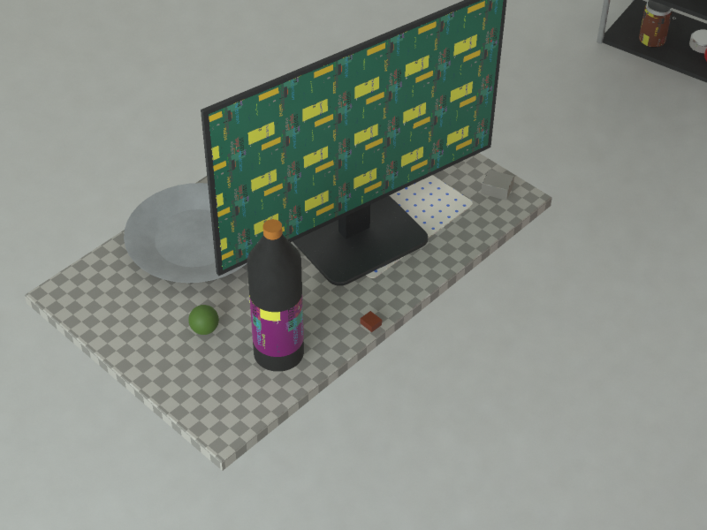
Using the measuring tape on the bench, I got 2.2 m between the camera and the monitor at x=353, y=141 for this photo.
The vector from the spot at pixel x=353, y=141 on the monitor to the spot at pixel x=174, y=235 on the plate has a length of 0.4 m.
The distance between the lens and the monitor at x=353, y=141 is 2.2 m.
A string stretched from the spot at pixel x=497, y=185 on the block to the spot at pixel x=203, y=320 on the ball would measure 0.6 m.
